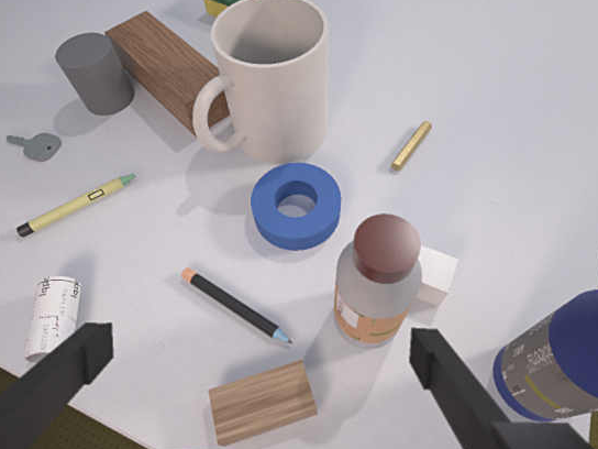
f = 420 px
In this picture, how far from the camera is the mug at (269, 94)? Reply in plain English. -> Approximately 0.284 m.
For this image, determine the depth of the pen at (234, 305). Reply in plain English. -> Roughly 0.281 m.
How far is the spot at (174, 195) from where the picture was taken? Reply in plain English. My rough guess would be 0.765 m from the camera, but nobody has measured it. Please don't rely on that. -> Maybe 0.339 m.
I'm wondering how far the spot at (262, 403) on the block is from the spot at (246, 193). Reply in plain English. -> They're about 0.159 m apart.
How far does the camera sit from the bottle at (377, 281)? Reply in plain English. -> Around 0.194 m.
